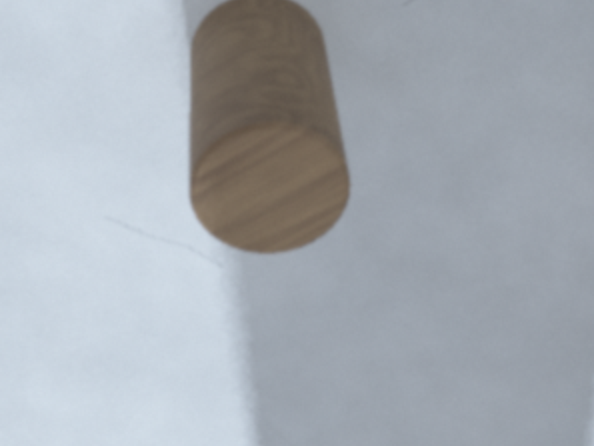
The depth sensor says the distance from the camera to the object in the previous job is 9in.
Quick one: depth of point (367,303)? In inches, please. about 10in
